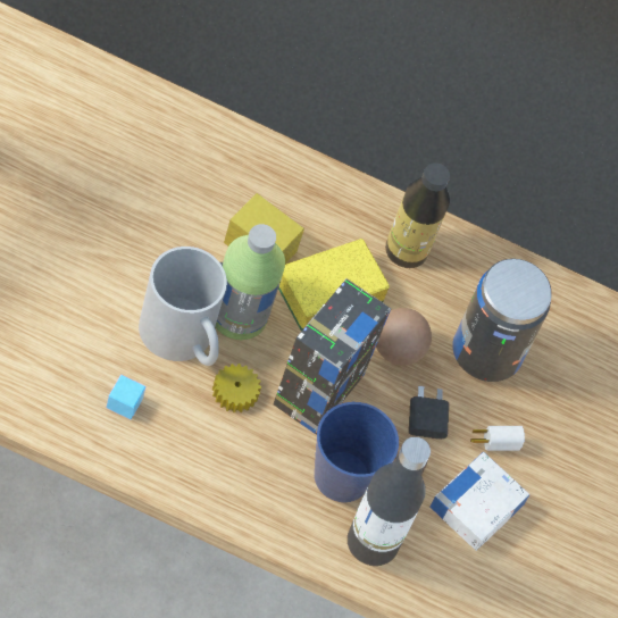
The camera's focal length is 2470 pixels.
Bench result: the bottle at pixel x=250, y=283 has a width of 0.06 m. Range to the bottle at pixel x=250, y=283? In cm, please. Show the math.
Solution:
True size ≈ 6.0 cm (as stated)
Opposite edges: (225, 274), (277, 290)
Size in the image = √((277 - 225)² + (290 - 274)²) = 54 px
Depth = focal length · true size / size in the image = 2470 · 6.0 / 54 = 274.4 cm
